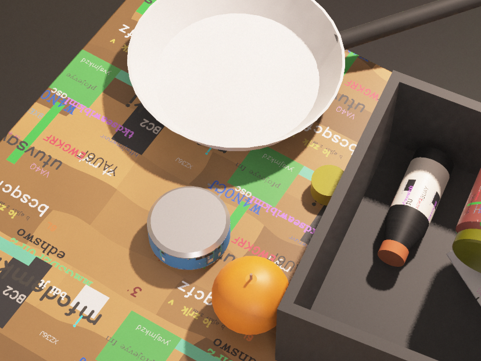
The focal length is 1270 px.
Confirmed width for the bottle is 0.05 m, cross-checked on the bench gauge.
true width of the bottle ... 0.05 m.
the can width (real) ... 0.09 m.
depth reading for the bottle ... 1.47 m.
